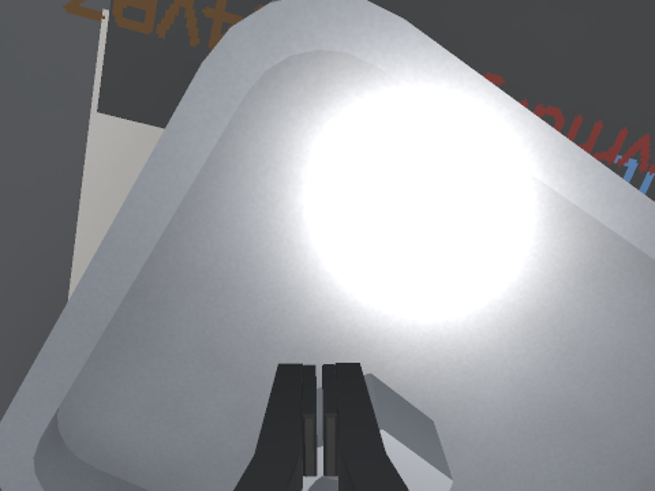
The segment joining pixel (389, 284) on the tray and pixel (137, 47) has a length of 6 cm.
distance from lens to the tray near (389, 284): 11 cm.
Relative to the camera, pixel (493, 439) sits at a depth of 12.6 cm.
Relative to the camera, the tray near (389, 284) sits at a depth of 11 cm.
